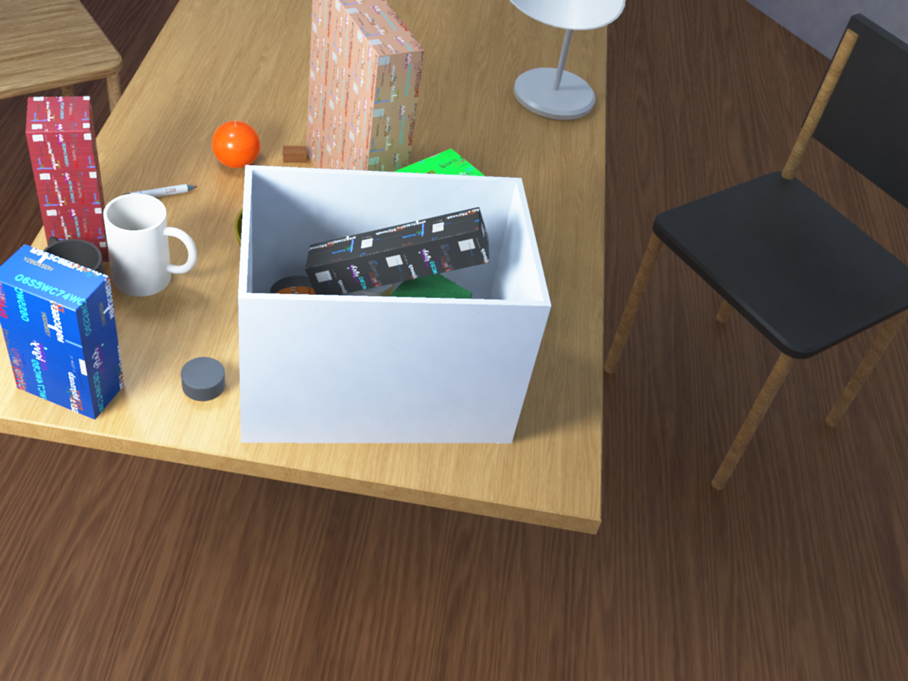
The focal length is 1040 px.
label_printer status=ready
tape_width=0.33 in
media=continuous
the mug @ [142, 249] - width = 3.7 in
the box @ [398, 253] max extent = 7.6 in
